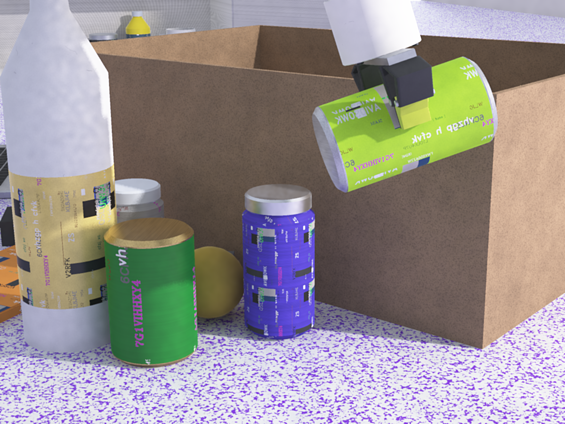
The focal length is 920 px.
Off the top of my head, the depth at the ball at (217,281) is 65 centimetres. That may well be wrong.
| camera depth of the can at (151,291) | 73.7 centimetres |
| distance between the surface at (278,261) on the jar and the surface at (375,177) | 15.9 centimetres |
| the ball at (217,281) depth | 82.4 centimetres |
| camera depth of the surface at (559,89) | 81.8 centimetres |
